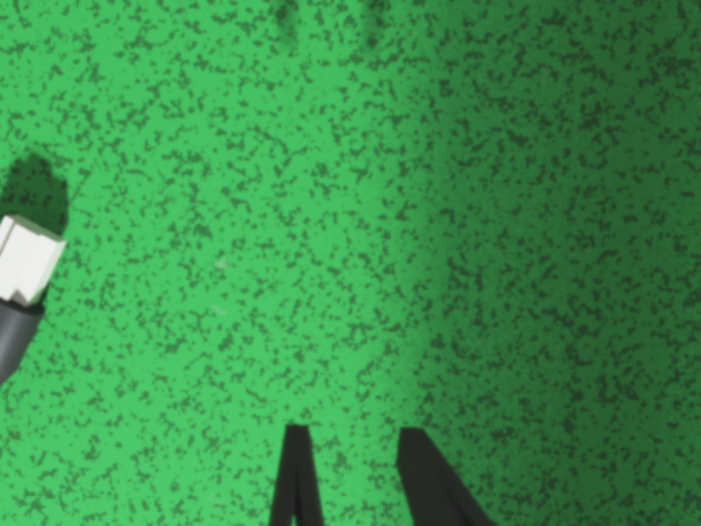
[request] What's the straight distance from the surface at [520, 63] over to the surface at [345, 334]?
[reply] The distance is about 6.6 centimetres.
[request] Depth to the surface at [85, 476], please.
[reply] Close to 14.3 centimetres.
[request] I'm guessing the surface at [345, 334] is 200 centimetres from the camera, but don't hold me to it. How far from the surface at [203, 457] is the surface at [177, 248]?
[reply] My estimate is 4.6 centimetres.
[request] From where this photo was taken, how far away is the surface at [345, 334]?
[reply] Somewhere near 14.7 centimetres.
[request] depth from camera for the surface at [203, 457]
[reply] About 14.6 centimetres from the camera.
